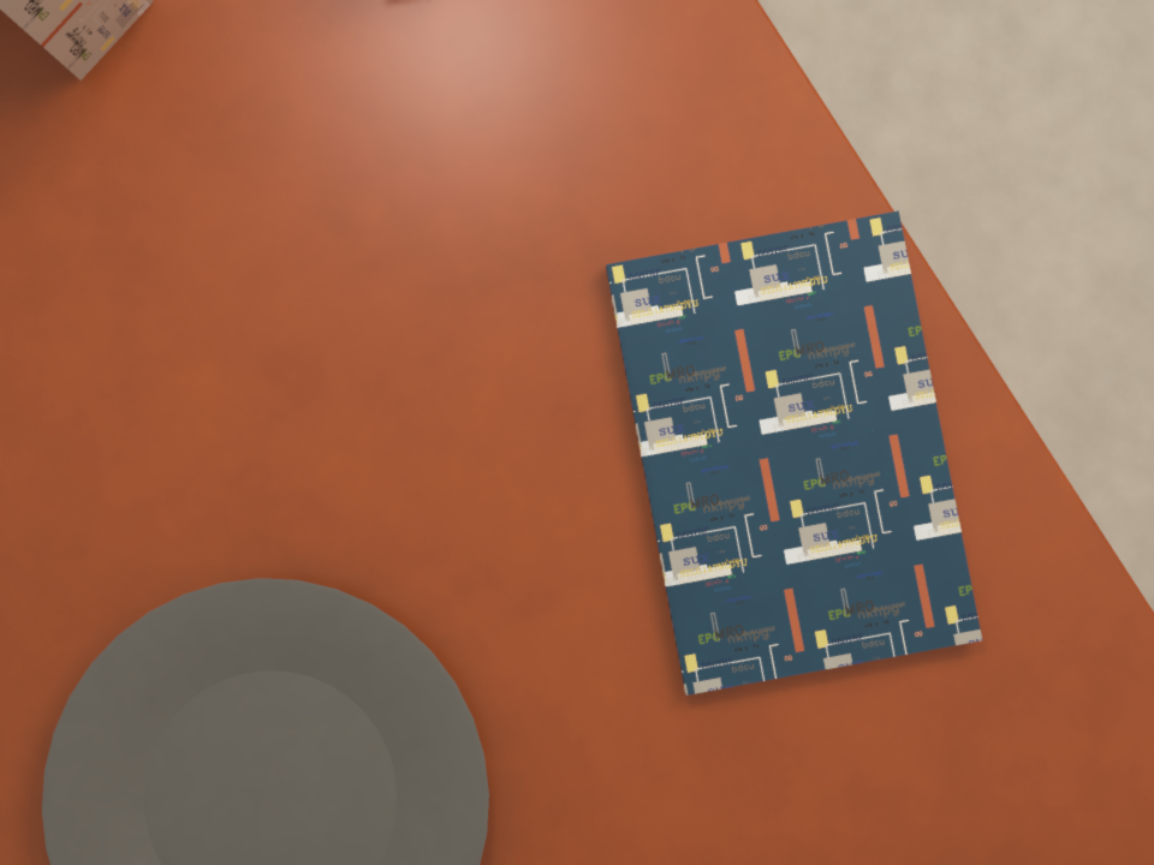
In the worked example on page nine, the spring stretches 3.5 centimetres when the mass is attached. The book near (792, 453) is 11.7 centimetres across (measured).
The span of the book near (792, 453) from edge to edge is 11.7 centimetres.
